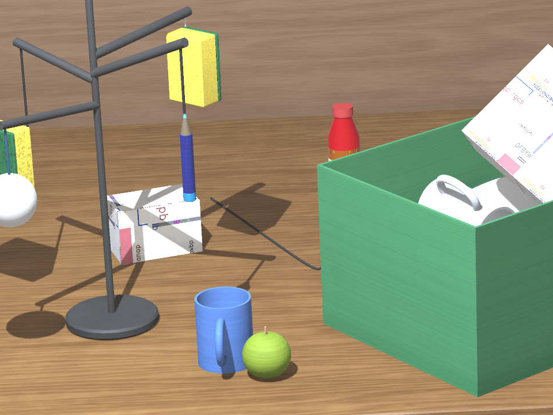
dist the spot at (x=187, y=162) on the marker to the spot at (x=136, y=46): 0.9 m
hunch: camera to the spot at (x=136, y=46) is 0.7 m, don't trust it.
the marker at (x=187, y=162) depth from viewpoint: 3 m
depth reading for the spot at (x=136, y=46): 3.8 m
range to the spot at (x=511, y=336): 2.9 m
